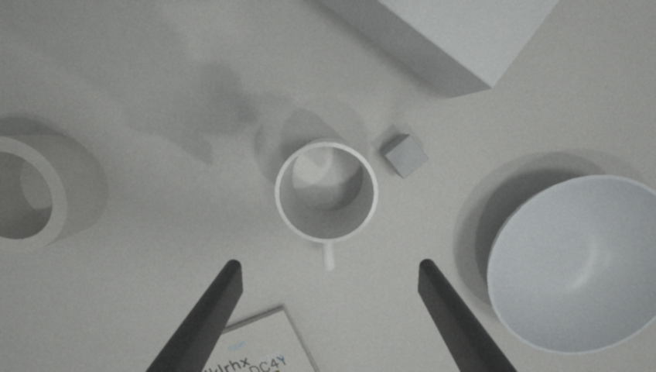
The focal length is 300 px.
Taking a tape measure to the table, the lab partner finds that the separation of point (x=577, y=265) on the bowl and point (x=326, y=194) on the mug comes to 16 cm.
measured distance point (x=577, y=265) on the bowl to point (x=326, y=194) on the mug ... 16 cm.
